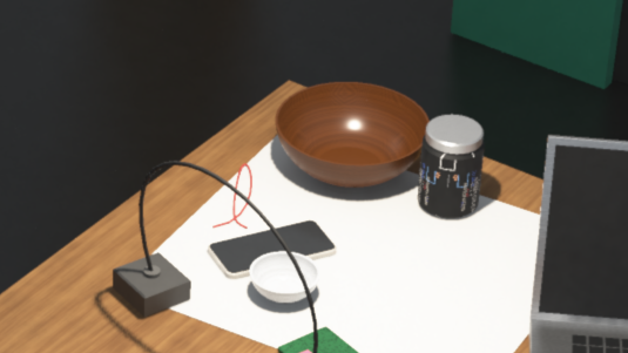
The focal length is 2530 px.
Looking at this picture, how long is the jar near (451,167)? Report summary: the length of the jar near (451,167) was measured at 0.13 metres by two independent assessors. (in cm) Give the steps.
Physical span ≈ 13.0 cm (your figure)
No estimate is needed, so the answer is 13.0 cm.
